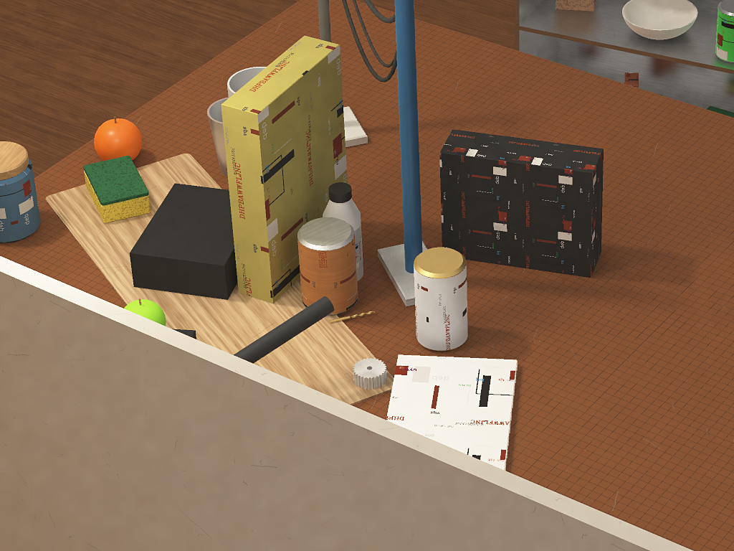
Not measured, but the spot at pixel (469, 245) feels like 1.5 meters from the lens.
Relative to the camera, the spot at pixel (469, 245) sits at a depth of 2.97 meters.
